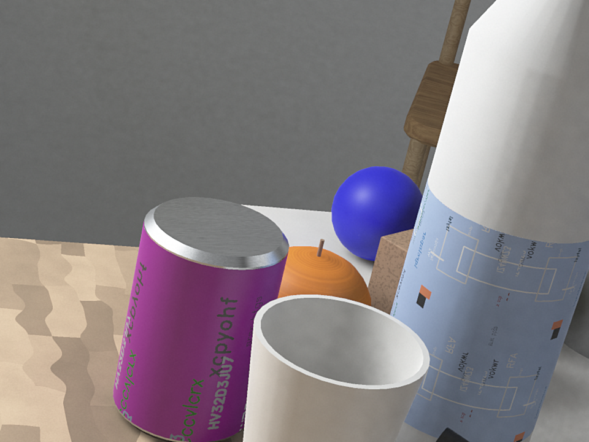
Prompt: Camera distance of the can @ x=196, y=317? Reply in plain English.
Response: 61.9 cm or so.

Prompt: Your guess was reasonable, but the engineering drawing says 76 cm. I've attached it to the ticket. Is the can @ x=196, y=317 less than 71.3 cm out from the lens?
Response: No.

